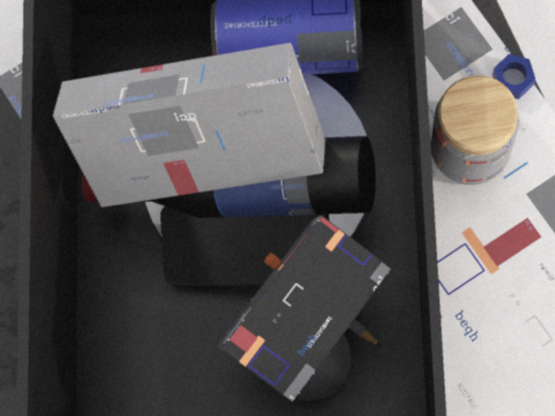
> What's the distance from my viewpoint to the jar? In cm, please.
113.3 centimeters
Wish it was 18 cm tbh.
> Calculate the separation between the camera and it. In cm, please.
113.3 centimeters
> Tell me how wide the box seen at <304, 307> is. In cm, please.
6.7 centimeters
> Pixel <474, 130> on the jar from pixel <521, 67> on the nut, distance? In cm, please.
13 centimeters
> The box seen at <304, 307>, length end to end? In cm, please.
12 centimeters
